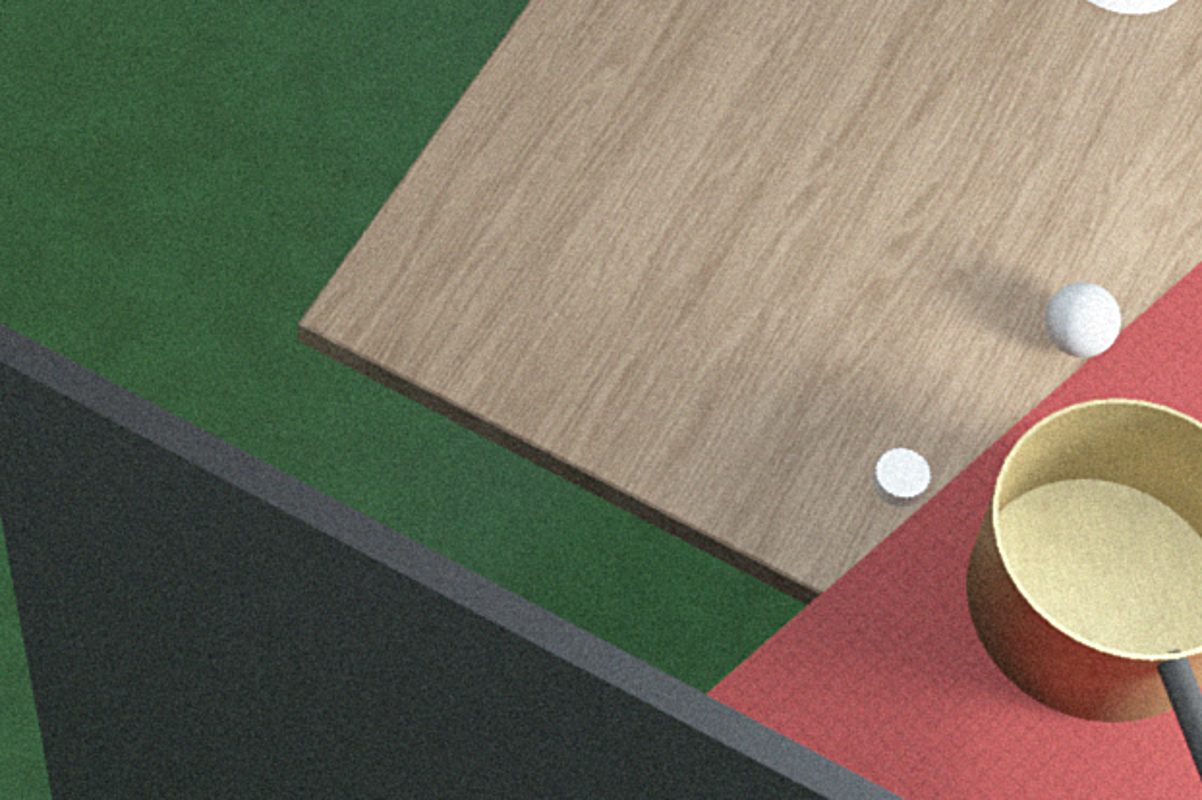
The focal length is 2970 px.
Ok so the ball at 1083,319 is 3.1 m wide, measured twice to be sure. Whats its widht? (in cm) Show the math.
3.1 m can't be right, so I'll go by the picture.
Depth ≈ 221.3 cm
Edges: (1046, 319), (1117, 319)
Size in the image = 1117 - 1046 = 71 px
Actual size = depth * size in the image / focal length = 221.3 * 71 / 2970 = 5.3 cm
